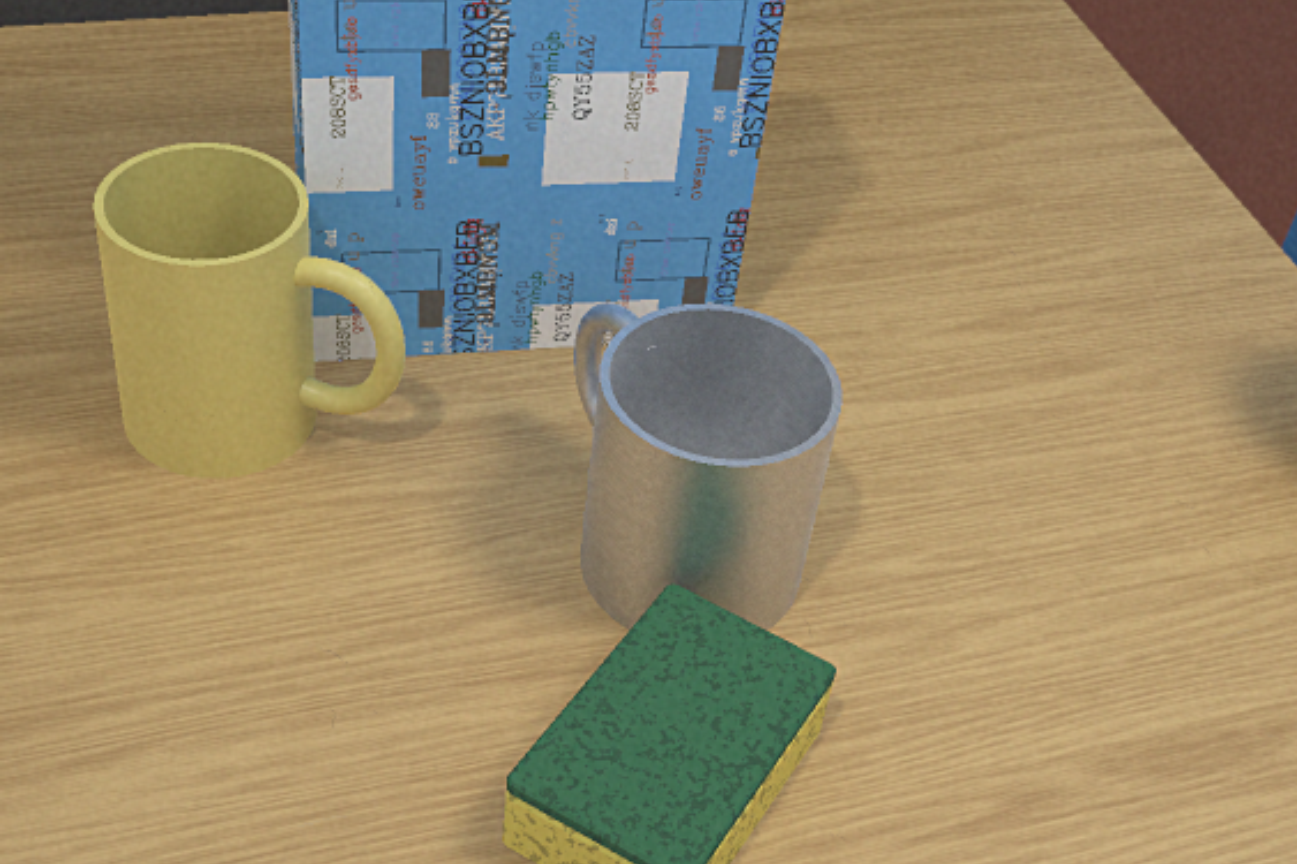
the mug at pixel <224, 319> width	0.089 m
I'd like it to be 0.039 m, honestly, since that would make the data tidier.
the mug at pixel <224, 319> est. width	0.089 m
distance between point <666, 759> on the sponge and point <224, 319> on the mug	0.206 m
